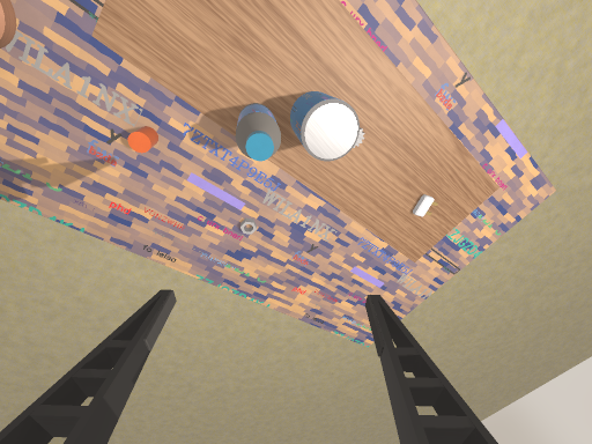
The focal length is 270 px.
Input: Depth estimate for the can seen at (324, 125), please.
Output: Maybe 320 mm.
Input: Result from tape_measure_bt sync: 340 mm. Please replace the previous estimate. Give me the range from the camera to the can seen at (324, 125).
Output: The answer is 340 mm.
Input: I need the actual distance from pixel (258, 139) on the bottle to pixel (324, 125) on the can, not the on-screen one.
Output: 92 mm
